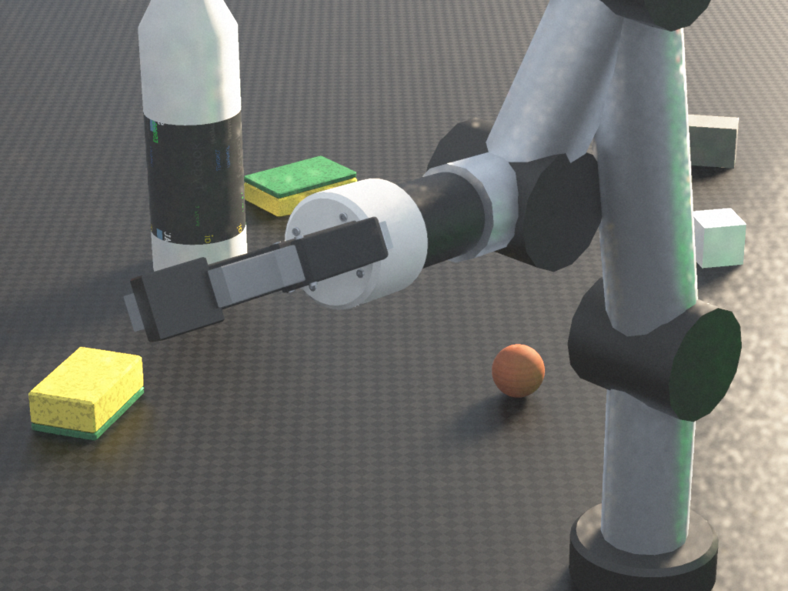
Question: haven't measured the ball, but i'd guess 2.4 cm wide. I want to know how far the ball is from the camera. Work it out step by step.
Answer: Actual size ~ 4.2 cm
Edge pixels: (492, 371), (544, 371)
Size in the image = 544 - 492 = 52 px
Focal length ~ 1910 px
Depth = focal length * actual size / size in the image = 1910 * 4.2 / 52 = 154.3 cm
